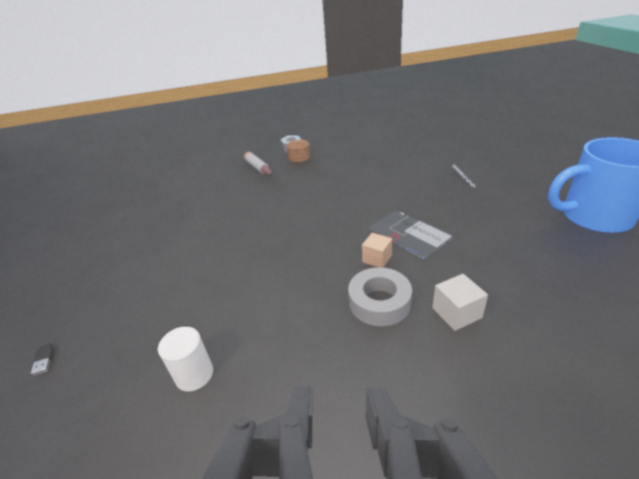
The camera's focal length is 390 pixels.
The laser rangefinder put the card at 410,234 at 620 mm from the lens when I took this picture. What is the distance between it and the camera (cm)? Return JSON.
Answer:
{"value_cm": 62}
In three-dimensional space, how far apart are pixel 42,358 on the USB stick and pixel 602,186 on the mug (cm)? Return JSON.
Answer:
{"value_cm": 78}
